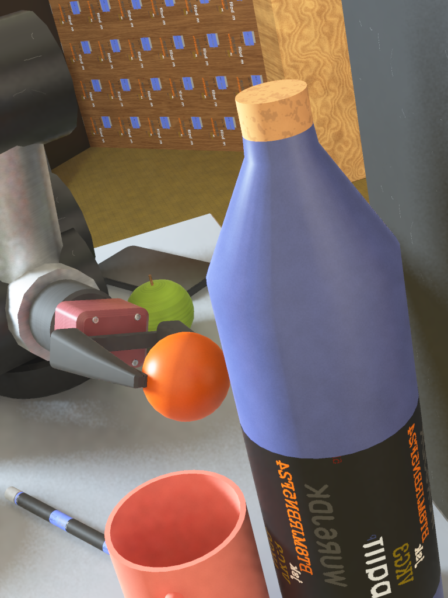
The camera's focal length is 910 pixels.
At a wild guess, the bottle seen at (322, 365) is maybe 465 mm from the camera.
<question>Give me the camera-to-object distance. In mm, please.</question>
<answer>386</answer>
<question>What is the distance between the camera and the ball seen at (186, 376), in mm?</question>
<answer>555</answer>
